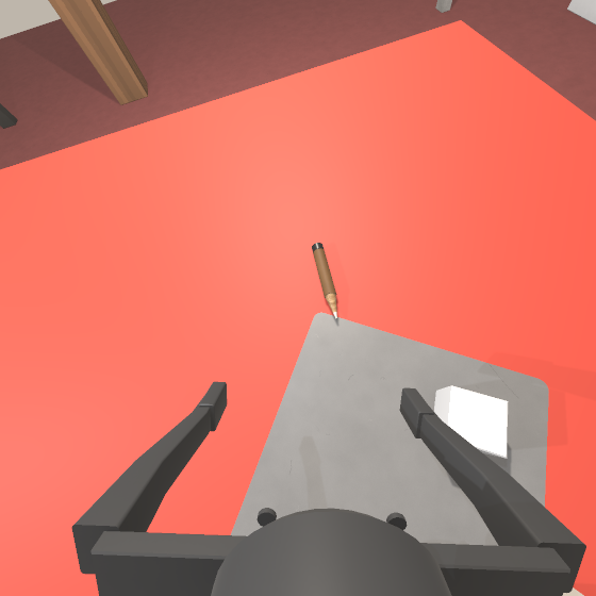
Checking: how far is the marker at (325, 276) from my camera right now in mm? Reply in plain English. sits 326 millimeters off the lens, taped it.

You said it's 326 millimetres.

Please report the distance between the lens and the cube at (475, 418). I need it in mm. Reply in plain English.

218 millimetres from the camera.

